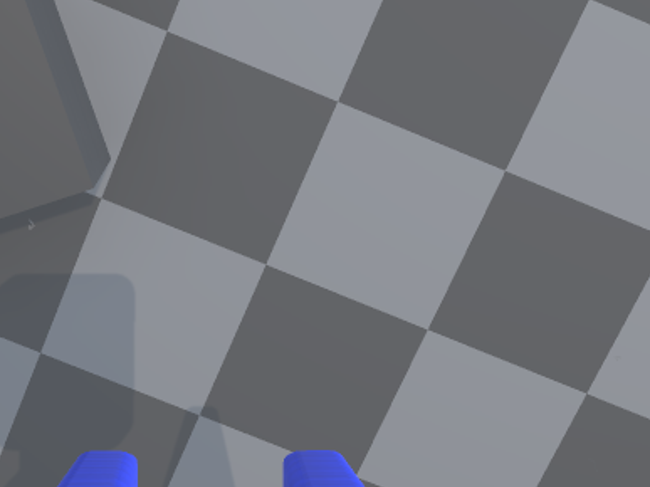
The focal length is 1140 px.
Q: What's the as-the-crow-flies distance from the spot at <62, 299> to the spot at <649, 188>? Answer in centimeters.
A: Roughly 16.1 cm
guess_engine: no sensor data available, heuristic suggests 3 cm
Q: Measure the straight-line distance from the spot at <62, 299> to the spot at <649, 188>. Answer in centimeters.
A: Roughly 16.1 cm
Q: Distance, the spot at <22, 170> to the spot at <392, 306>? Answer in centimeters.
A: Roughly 11 cm
